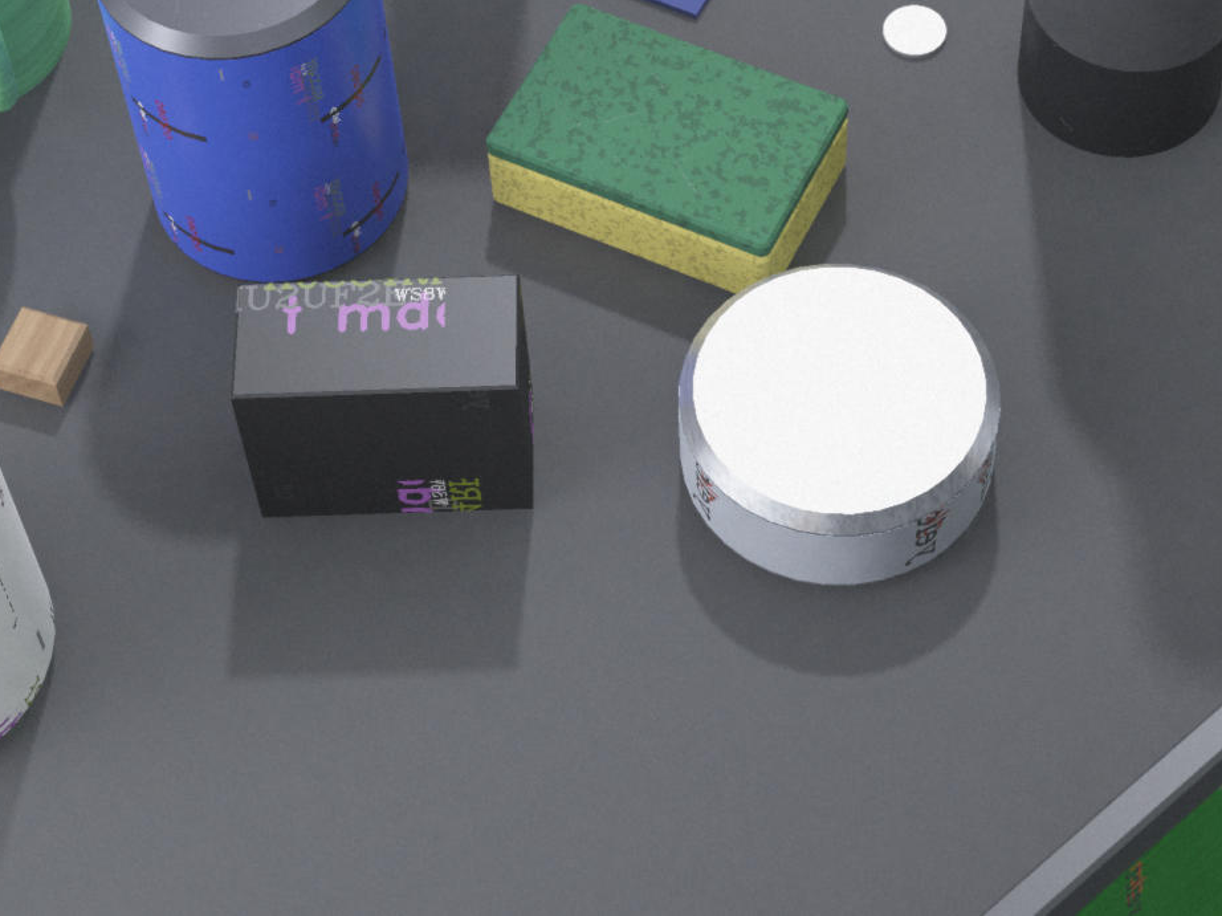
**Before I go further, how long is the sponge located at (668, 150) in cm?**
Around 9 cm

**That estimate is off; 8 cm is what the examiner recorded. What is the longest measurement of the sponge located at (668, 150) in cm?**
8 cm

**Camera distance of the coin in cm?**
Around 80 cm

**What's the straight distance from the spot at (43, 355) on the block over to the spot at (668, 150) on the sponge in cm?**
Around 16 cm

